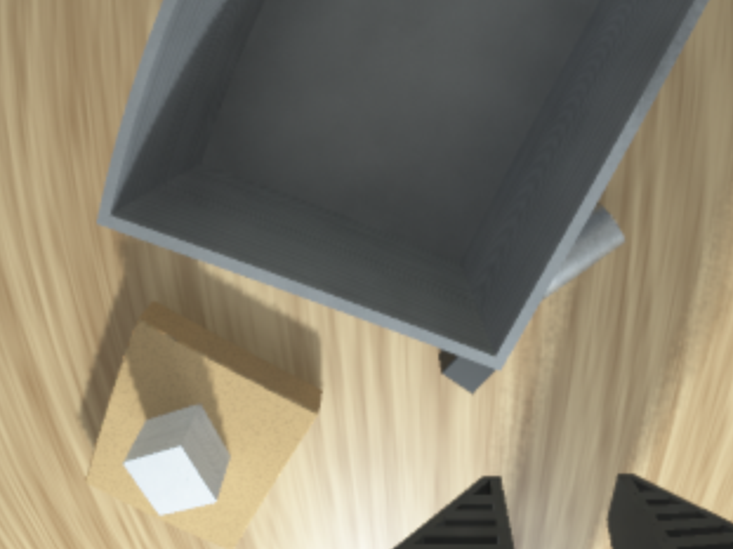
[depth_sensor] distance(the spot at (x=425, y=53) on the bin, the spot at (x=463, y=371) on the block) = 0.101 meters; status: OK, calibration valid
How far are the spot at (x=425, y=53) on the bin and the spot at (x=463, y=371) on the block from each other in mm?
101
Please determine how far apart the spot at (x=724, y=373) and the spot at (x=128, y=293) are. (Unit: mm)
232
